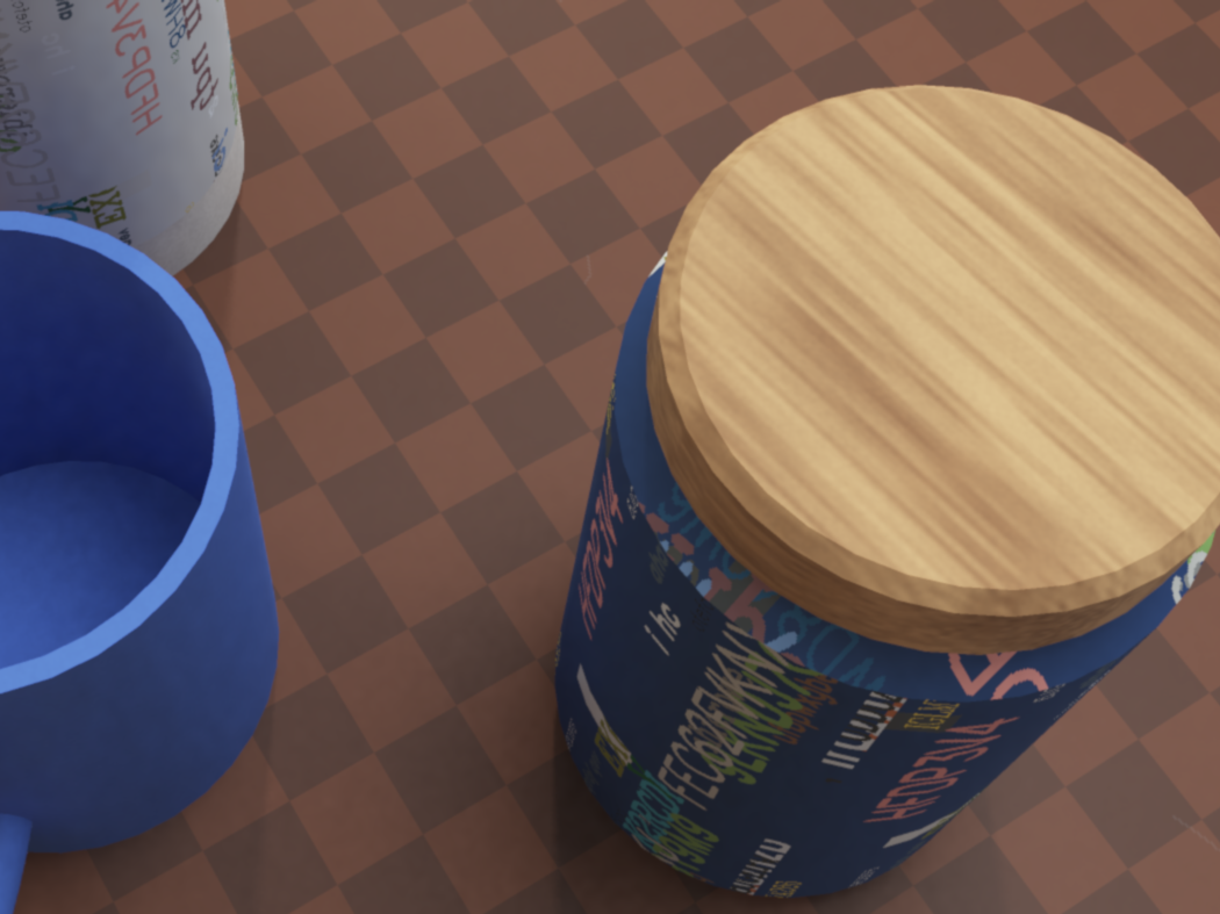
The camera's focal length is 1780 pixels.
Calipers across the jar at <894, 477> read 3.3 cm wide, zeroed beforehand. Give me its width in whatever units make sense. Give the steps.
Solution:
Real size = 3.3 cm, as given
So the width is 3.3 cm.
